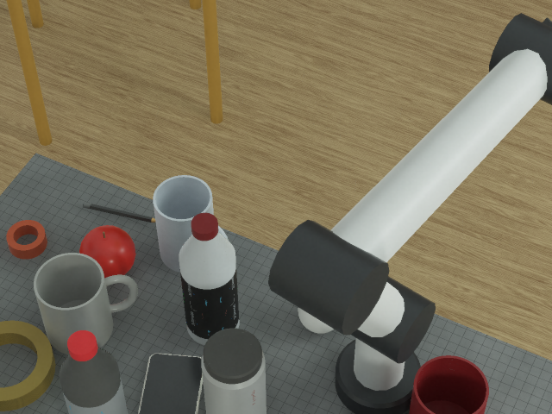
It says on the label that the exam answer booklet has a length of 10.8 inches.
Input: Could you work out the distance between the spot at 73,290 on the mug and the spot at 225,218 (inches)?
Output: 42.1 inches
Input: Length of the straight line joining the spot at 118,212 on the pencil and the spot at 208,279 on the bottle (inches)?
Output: That's roughly 10.9 inches.
